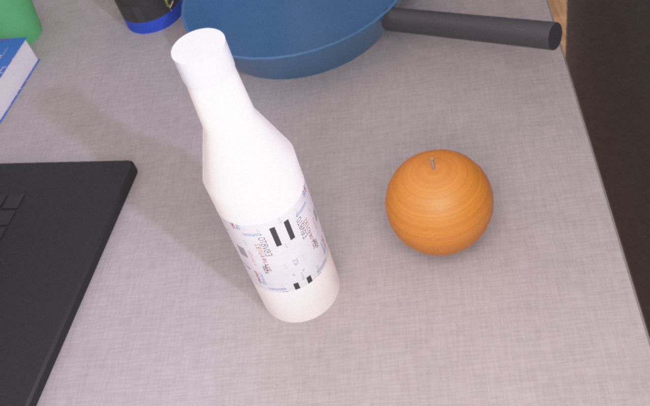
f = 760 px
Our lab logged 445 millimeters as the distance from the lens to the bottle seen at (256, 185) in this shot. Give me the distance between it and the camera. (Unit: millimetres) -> 445 millimeters
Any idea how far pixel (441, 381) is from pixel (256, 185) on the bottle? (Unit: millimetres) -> ~181 millimeters
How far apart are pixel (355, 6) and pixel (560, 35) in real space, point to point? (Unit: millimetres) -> ~250 millimeters
